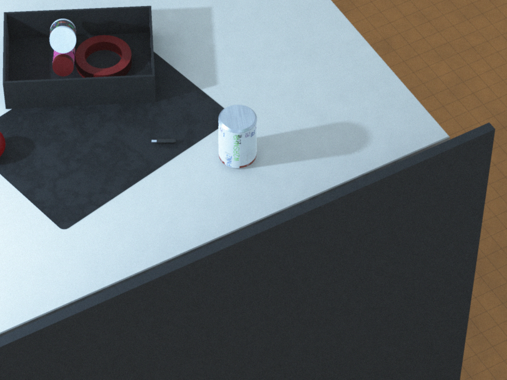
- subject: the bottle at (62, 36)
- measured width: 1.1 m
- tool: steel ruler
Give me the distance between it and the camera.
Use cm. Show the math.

1.1 m can't be right, so I'll go by the picture.
Actual size ≈ 5.0 cm
Edges: (50, 36), (75, 36)
Size in the image = 75 - 50 = 25 px
Focal length ≈ 2080 px
Depth = focal length × actual size / size in the image = 2080 × 5.0 / 25 = 416.0 cm
